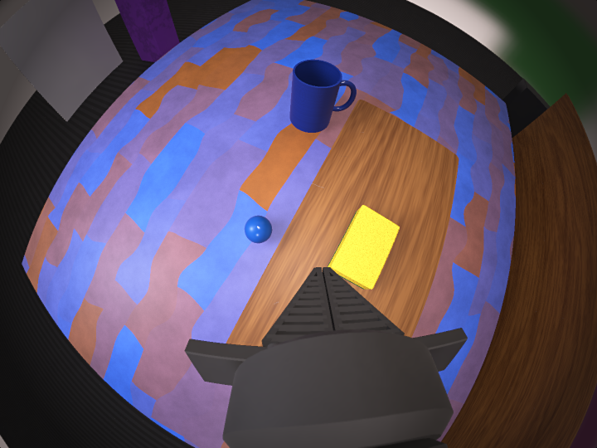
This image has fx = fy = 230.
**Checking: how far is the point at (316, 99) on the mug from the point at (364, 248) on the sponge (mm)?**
233mm

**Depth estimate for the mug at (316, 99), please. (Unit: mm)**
319mm

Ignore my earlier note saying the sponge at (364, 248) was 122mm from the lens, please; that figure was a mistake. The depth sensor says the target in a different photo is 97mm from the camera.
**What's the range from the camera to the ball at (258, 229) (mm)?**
307mm

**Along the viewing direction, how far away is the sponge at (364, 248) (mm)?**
315mm

